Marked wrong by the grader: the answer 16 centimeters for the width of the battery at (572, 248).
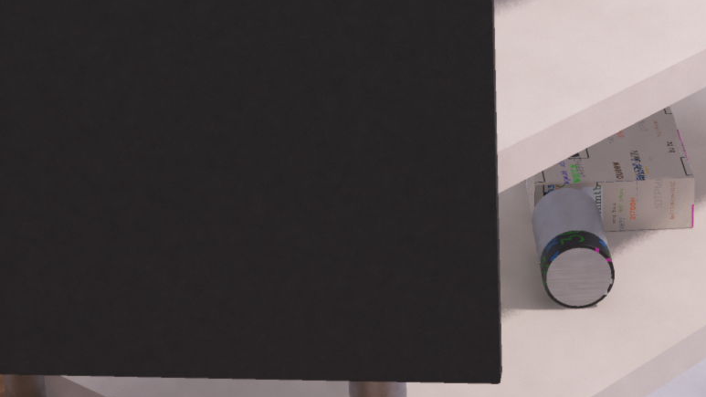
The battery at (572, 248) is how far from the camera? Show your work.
Actual span ≈ 3.2 cm
Endpoints: (538, 256), (605, 240)
Apparent span = √((605 - 538)² + (256 - 240)²) = 69 px
Focal length ≈ 2430 px
Depth = focal length · actual span / apparent span = 2430 · 3.2 / 69 = 112.7 cm
